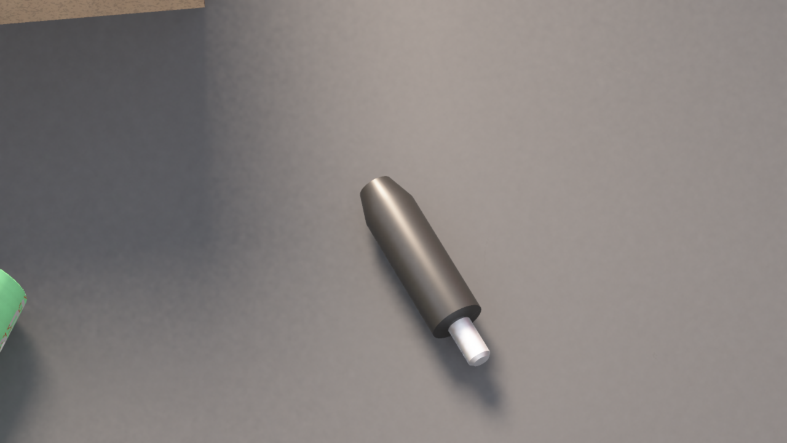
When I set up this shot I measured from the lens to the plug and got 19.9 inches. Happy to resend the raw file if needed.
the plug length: 1.6 inches.
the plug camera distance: 19.9 inches.
